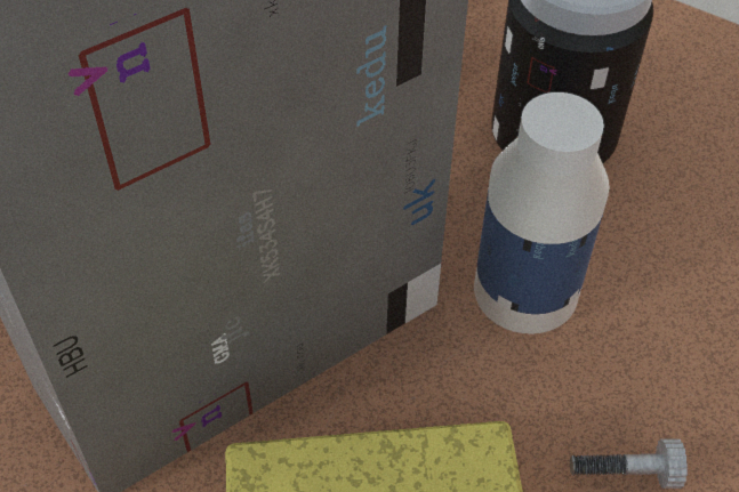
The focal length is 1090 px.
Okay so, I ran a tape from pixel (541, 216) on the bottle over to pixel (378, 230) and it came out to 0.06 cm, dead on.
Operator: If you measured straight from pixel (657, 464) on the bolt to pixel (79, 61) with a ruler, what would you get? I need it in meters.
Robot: 0.27 m
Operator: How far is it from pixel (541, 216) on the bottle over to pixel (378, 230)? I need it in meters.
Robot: That 0.06 cm doesn't fit this picture. I'd estimate 0.06 m.
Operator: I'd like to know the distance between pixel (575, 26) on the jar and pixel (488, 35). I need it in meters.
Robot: 0.14 m
